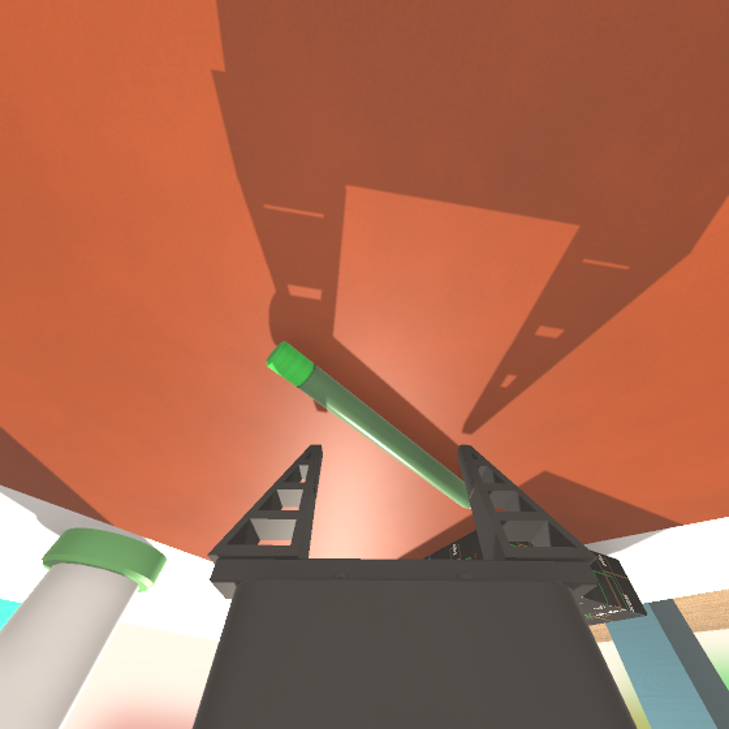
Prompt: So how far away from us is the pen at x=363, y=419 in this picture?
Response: Approx. 4.3 inches.

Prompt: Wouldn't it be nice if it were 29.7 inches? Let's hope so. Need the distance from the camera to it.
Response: Approx. 4.3 inches.

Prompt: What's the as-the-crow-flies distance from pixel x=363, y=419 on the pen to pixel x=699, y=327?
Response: Approx. 4.3 inches.

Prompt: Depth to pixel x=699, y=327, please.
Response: Approx. 3.4 inches.

